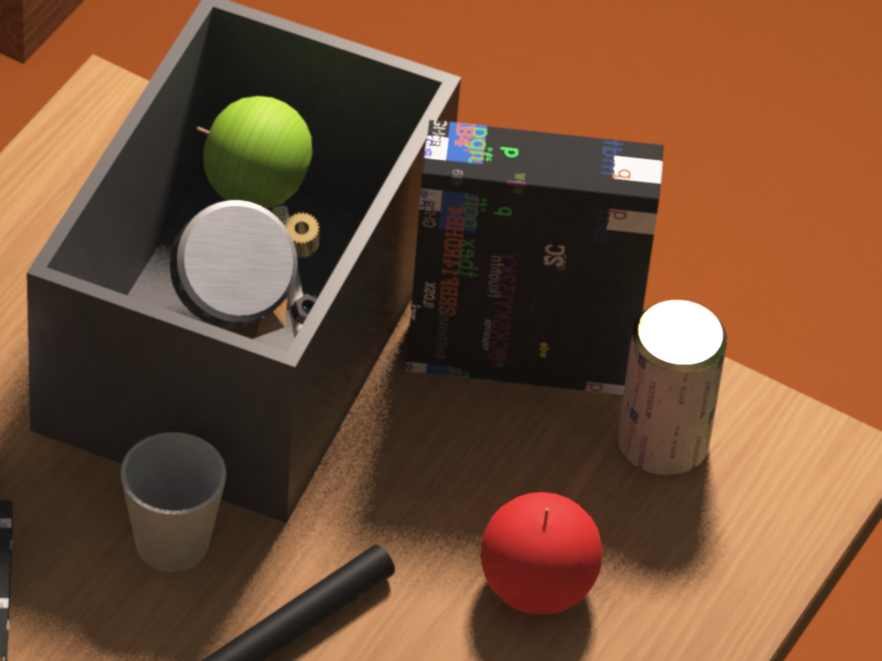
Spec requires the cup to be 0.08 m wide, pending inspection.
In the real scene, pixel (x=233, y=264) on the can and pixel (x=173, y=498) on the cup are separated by 0.17 m, point to point.
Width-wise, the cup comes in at 0.07 m.
